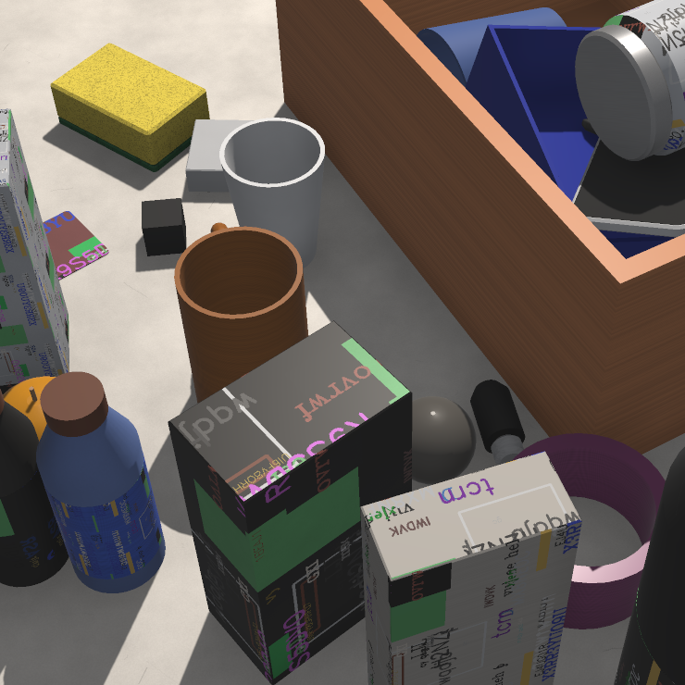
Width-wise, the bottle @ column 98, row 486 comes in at 5 cm.
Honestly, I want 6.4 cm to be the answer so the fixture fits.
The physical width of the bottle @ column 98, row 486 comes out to 5 cm.
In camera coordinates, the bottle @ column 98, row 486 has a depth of 65.4 cm.
